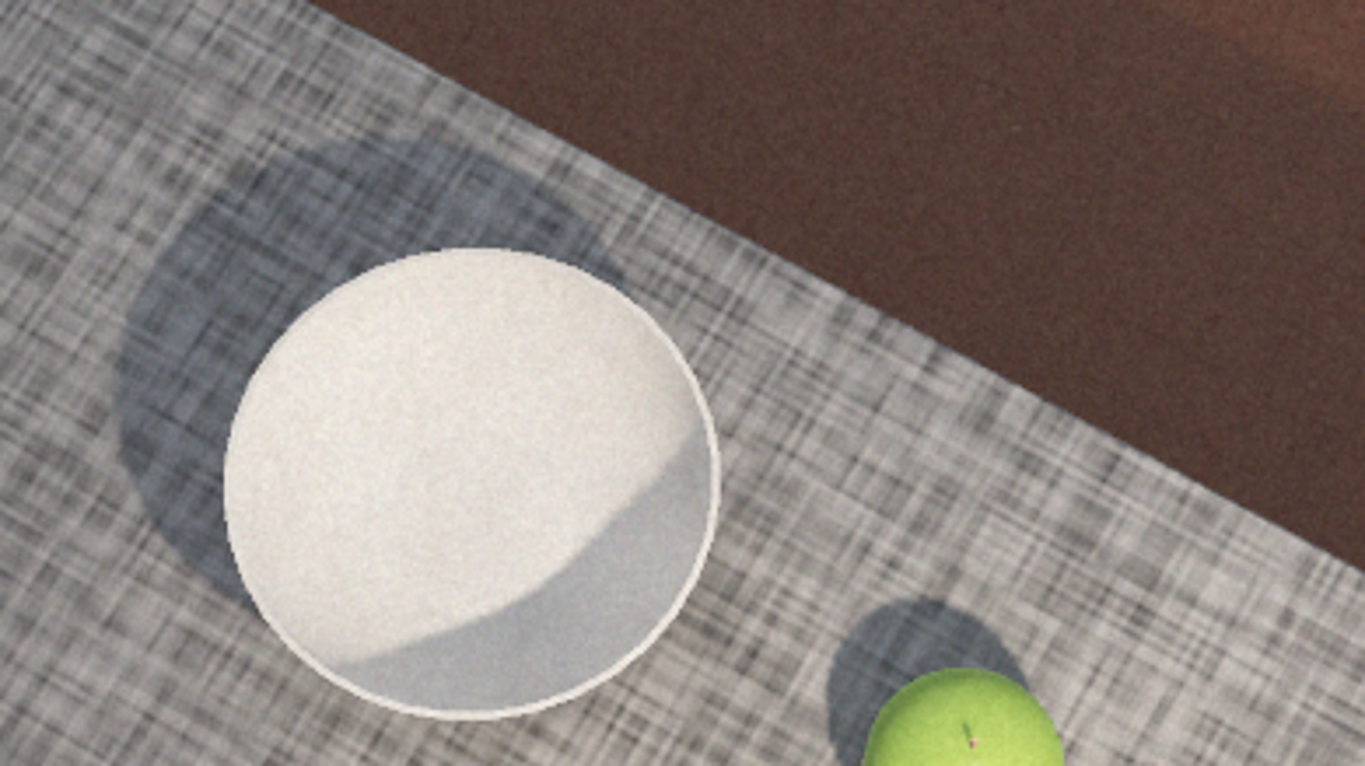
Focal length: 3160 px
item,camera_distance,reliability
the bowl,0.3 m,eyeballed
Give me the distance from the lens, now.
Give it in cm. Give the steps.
Physical span ≈ 19.7 cm
Opposite edges: (225, 484), (719, 484)
Apparent span = 719 - 225 = 494 px
Distance from the camera = focal length * physical span / apparent span = 3160 * 19.7 / 494 = 126.0 cm
